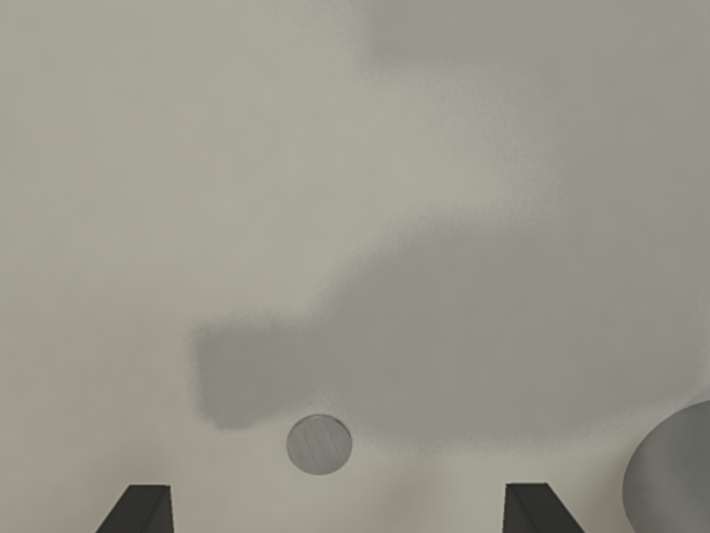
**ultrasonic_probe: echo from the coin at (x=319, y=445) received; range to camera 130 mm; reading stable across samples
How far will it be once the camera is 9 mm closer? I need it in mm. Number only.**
121

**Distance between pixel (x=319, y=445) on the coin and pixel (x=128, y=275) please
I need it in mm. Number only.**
66

